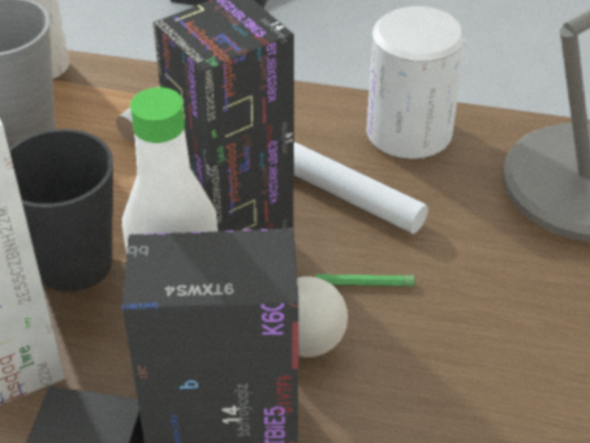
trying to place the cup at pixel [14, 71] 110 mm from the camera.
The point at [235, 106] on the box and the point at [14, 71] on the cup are 240 mm apart.
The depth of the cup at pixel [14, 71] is 862 mm.
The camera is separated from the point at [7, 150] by 608 mm.
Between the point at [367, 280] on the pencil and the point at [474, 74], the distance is 1651 mm.
